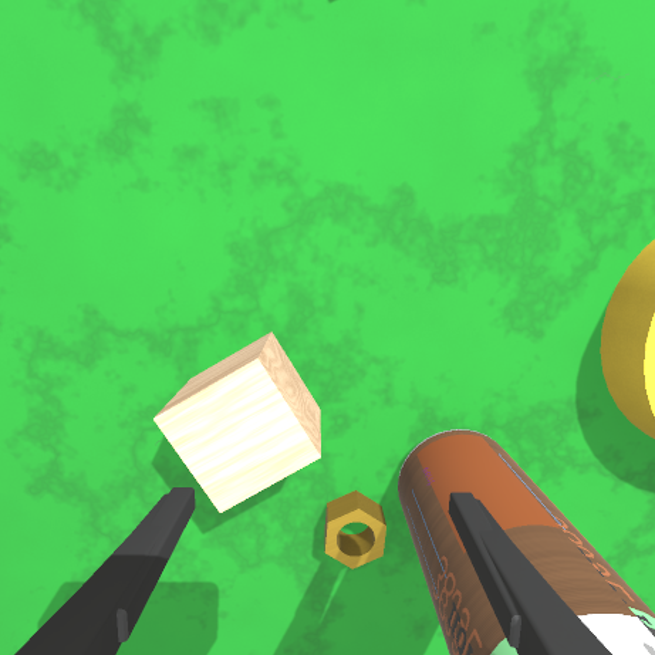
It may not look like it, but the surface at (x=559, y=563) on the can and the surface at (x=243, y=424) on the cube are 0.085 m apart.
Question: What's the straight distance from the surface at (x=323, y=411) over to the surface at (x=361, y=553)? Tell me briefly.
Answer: 0.057 m

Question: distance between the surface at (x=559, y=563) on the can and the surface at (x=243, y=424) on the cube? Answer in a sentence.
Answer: I'll go with the given 0.085 m.

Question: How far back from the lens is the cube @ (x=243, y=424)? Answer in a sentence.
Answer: The depth is 0.119 m.

